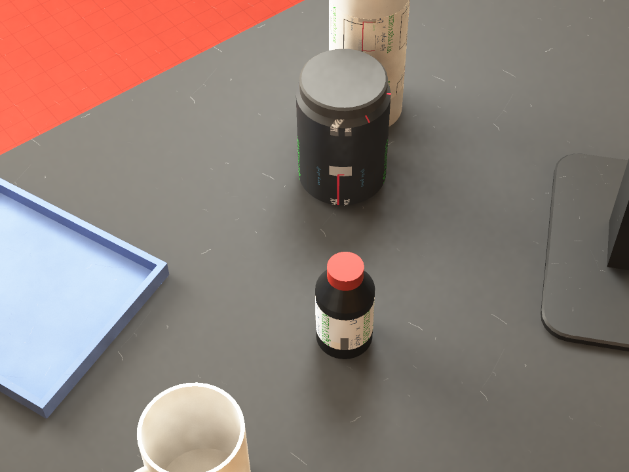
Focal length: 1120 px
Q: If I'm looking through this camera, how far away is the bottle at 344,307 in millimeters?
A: approx. 913 mm
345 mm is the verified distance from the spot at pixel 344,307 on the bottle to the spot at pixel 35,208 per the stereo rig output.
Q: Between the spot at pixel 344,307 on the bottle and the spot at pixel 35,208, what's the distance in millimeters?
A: 345 mm
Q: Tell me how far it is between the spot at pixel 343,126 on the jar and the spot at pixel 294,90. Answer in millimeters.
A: approx. 204 mm
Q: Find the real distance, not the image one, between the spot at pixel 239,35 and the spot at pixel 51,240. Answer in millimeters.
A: approx. 334 mm
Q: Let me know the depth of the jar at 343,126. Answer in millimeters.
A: approx. 993 mm
